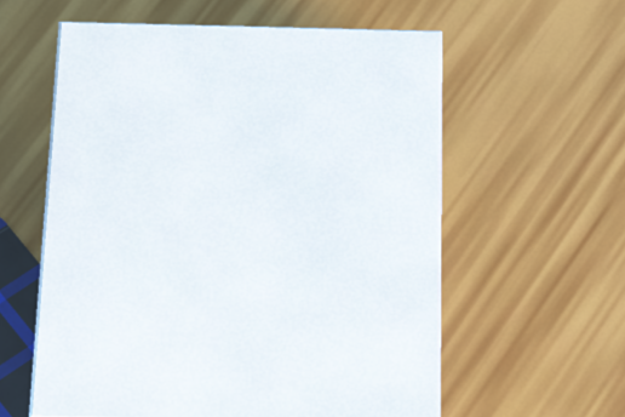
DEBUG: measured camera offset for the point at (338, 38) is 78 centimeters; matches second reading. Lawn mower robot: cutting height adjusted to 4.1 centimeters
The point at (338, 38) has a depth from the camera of 78 centimeters.
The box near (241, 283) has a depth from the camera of 74.8 centimeters.
